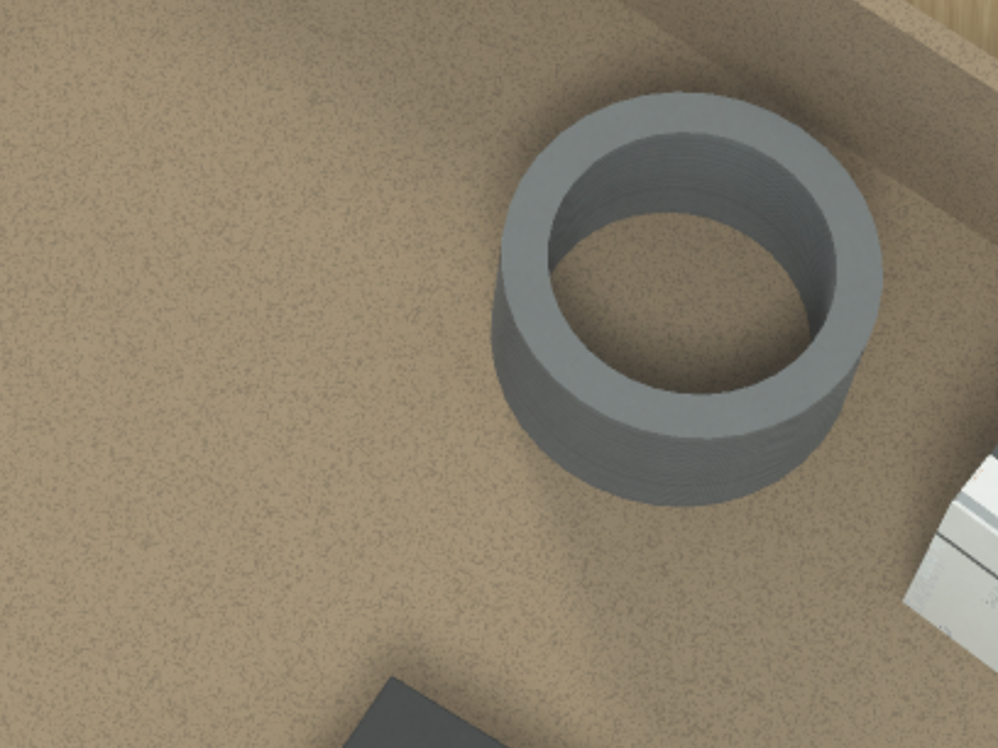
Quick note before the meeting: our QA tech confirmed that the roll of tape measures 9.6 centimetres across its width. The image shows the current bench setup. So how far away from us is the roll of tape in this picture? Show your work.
Physical size = 9.6 cm, as given
Opposite edges: (505, 231), (856, 366)
Apparent size = √((856 - 505)² + (366 - 231)²) = 376 px
Focal length ≈ 3390 px
Depth = focal length × physical size / apparent size = 3390 × 9.6 / 376 = 86.6 cm
